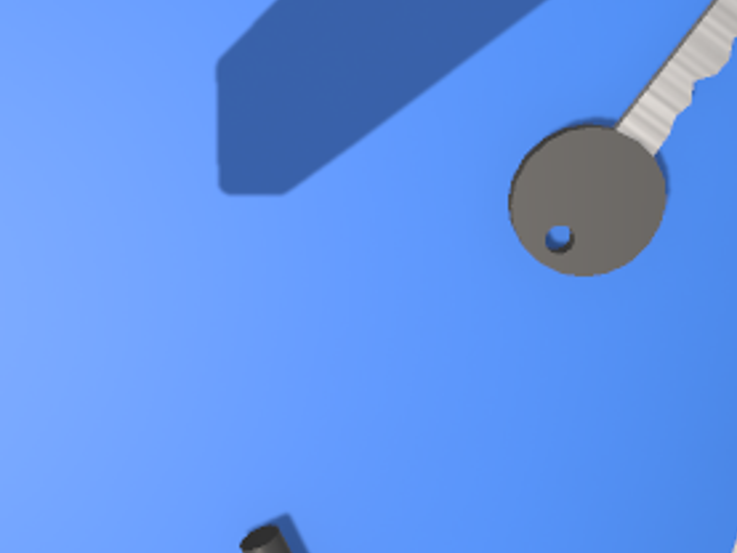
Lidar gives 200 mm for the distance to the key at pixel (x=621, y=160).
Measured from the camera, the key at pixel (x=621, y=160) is 200 mm away.
